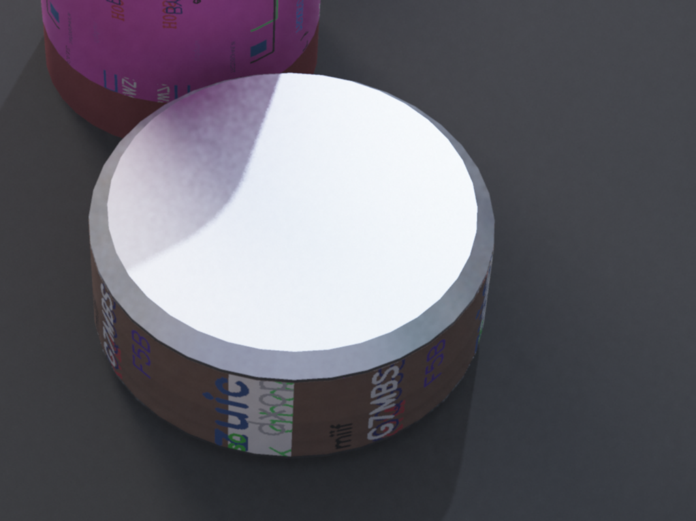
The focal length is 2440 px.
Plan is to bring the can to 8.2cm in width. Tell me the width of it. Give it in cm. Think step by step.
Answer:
Distance from the camera ≈ 50.4 cm
Edges: (92, 277), (492, 253)
Span in pixels = √((492 − 92)² + (277 − 253)²) = 401 px
Physical span = distance from the camera × span in pixels ÷ focal length = 50.4 × 401 ÷ 2440 = 8.3 cm
